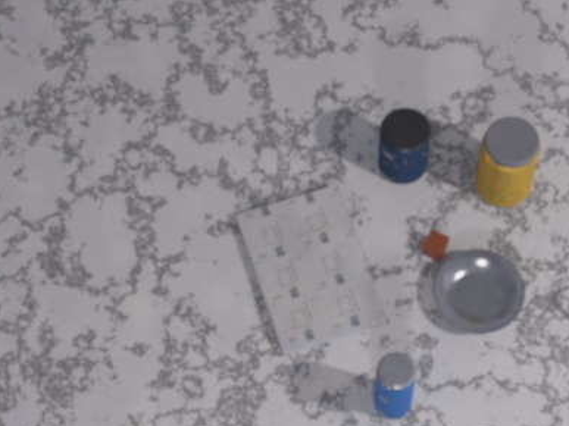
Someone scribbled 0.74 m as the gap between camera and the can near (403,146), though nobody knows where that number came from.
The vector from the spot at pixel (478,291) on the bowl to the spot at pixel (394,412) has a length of 0.23 m.
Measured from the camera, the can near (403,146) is 2.38 m away.
